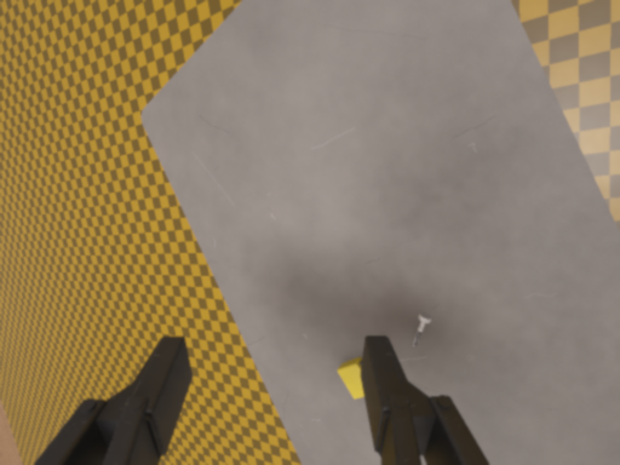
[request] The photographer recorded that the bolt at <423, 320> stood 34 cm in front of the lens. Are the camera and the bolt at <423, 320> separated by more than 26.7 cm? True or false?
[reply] True
